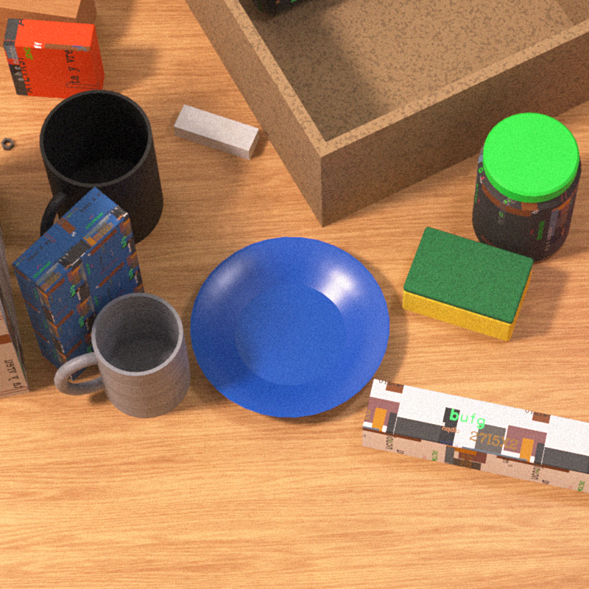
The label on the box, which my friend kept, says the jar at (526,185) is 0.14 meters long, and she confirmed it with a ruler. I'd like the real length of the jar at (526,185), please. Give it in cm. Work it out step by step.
True span = 14.0 cm, as given
No estimate is needed, so the answer is 14.0 cm.
